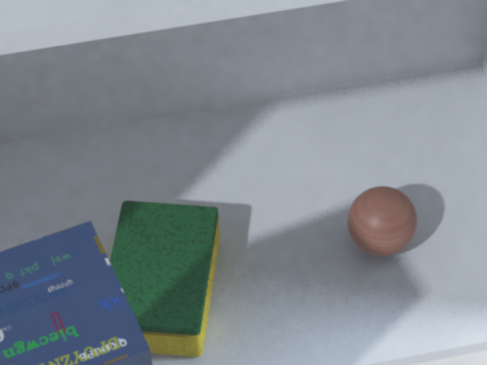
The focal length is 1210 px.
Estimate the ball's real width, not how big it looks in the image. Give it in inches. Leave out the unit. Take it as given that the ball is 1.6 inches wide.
1.6

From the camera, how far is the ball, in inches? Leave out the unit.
27.6

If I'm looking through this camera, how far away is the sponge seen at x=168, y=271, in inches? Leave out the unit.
27.3

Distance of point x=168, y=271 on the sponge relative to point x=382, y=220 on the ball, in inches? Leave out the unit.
5

